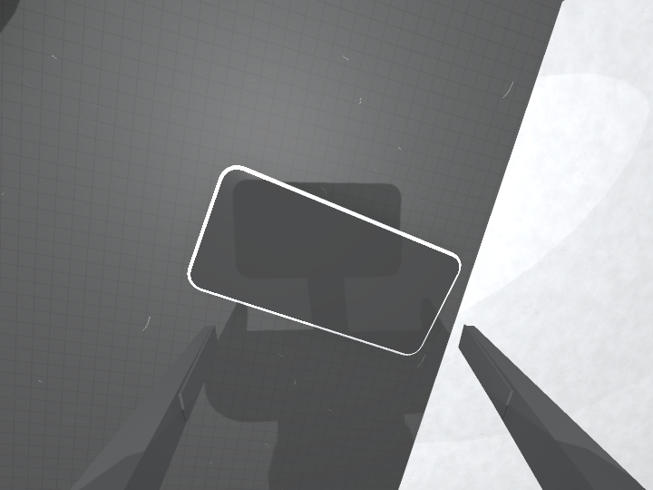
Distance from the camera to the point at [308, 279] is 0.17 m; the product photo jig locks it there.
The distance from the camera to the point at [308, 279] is 0.17 m.
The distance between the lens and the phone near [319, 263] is 0.17 m.
